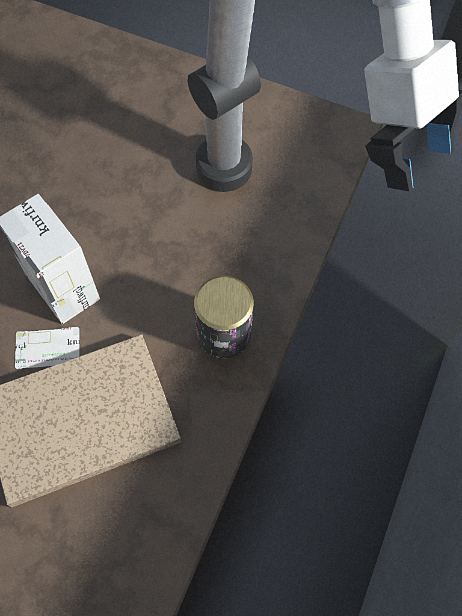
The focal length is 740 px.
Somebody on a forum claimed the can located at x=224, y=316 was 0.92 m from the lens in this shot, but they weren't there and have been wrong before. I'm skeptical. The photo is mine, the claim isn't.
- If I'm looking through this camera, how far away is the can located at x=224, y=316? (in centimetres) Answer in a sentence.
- Along the camera's viewing axis, the can located at x=224, y=316 is 90.5 cm out.
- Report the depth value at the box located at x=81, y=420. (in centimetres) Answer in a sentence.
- The range from the camera to the box located at x=81, y=420 is 93.9 cm.
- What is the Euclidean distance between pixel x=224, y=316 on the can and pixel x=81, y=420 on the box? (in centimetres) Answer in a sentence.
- The straight-line distance between pixel x=224, y=316 on the can and pixel x=81, y=420 on the box is 22.7 cm.
